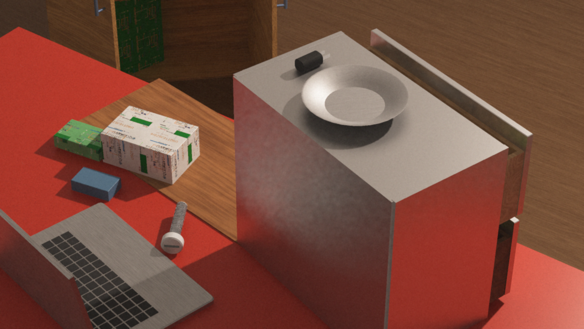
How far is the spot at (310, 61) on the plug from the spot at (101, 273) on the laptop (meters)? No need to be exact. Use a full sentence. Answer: The spot at (310, 61) on the plug and the spot at (101, 273) on the laptop are 0.5 meters apart.
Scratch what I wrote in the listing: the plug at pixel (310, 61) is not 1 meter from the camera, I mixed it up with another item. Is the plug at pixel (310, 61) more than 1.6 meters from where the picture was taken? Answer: Yes
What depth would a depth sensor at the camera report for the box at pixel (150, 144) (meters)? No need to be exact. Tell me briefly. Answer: The depth of the box at pixel (150, 144) is 2.5 meters.
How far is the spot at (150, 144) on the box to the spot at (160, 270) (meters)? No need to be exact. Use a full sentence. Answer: From the spot at (150, 144) on the box to the spot at (160, 270) it is 0.3 meters.
